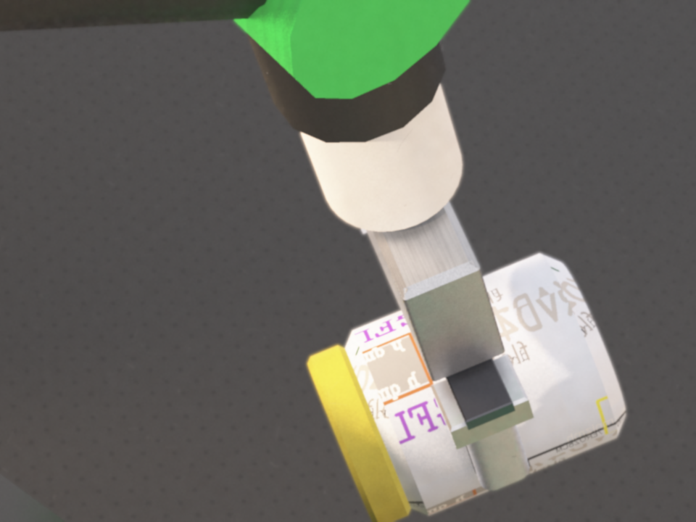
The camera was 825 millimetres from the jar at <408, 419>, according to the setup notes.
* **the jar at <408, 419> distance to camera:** 825 millimetres.
